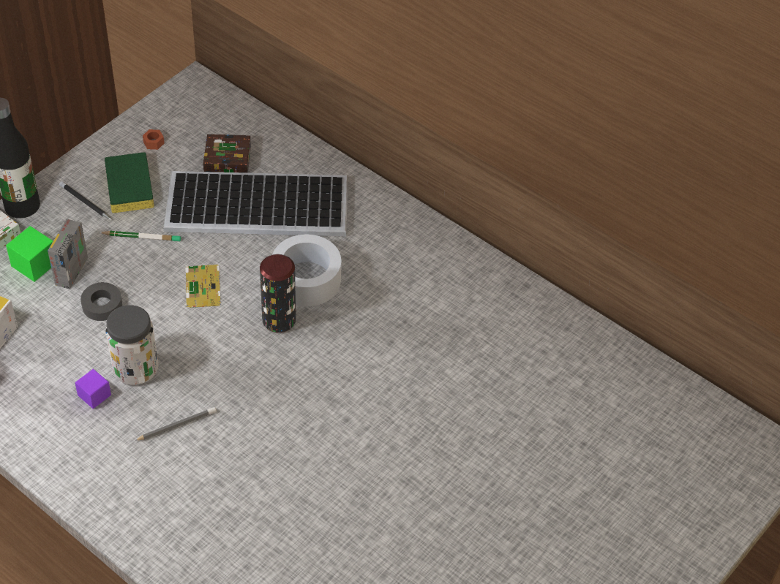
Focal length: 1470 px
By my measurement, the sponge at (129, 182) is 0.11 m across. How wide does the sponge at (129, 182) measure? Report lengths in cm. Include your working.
Real size = 11.0 cm, as given
No estimate is needed, so the answer is 11.0 cm.
